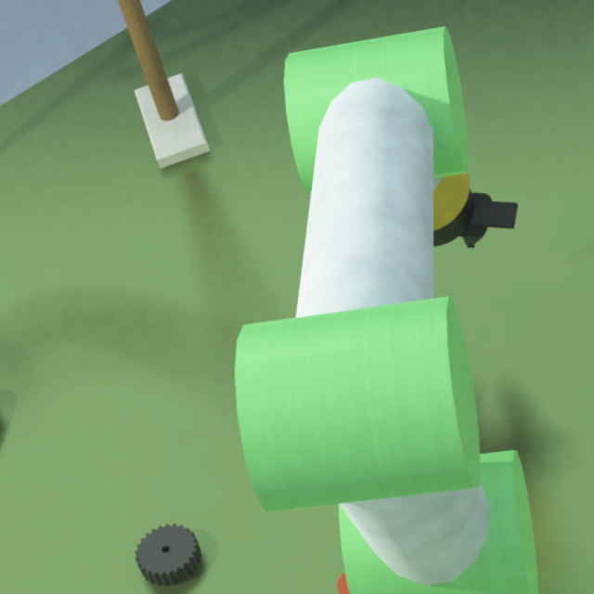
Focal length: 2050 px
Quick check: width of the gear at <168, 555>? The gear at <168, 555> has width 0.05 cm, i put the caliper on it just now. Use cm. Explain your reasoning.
0.05 cm can't be right, so I'll go by the picture.
Distance from the camera: about 159.6 cm
Edge pixels: (139, 568), (196, 542)
Size in the image = sqrt((196 - 139)^2 + (568 - 542)^2) = 63 px
Actual size = distance from the camera * size in the image / focal length = 159.6 * 63 / 2050 = 4.9 cm
